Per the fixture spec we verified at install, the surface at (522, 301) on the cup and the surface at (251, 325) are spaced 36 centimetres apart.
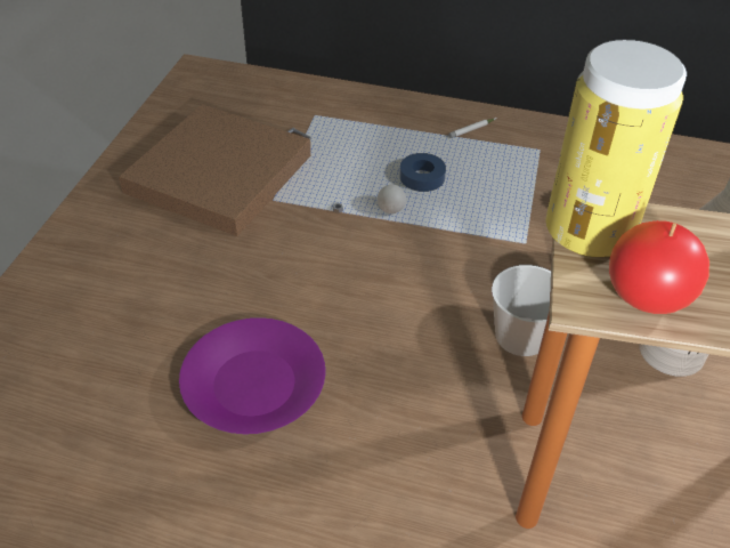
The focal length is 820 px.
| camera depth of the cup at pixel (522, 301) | 109.5 centimetres |
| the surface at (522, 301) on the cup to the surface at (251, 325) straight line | 36 centimetres |
